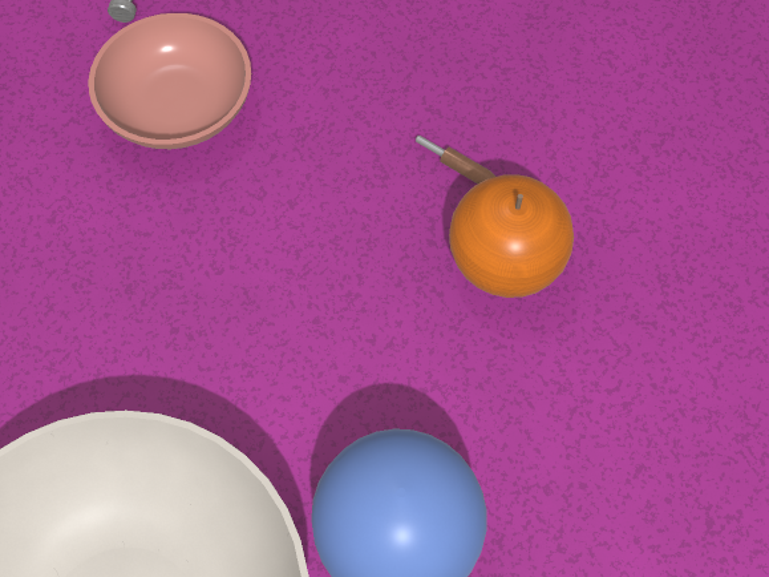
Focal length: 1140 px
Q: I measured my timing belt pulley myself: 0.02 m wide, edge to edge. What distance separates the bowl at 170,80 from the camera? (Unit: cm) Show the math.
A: Real size ~ 8.6 cm
Opposite edges: (89, 81), (250, 81)
Size in pixels = 250 - 89 = 161 px
Depth = focal length * real size / size in pixels = 1140 * 8.6 / 161 = 60.9 cm
